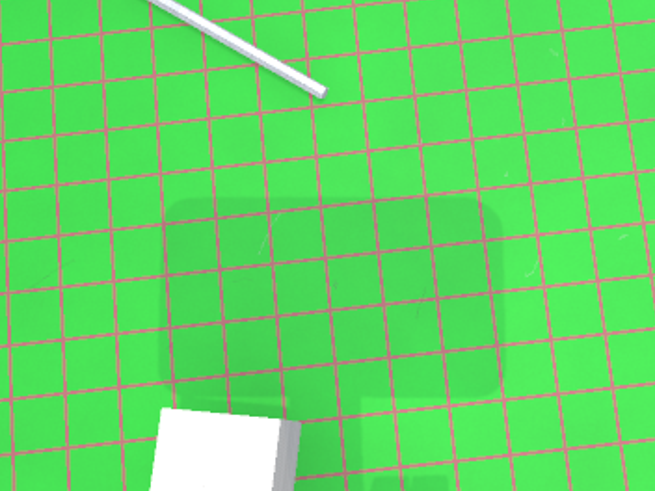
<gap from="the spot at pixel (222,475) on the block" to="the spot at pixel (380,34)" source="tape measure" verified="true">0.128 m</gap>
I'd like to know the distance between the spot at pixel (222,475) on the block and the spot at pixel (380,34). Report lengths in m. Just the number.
0.128
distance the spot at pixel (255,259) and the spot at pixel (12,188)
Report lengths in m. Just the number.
0.071
